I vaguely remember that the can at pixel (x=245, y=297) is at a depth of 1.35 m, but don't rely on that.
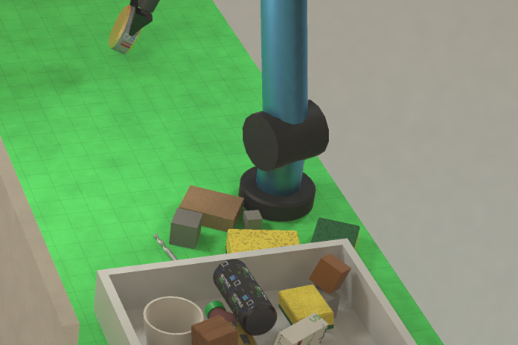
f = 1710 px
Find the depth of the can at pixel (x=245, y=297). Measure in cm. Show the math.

True span: about 5.2 cm
Edges: (229, 307), (259, 287)
Span in the image = sqrt((259 - 229)^2 + (307 - 287)^2) = 36 px
Distance from the camera = focal length * true span / span in the image = 1710 * 5.2 / 36 = 247.0 cm
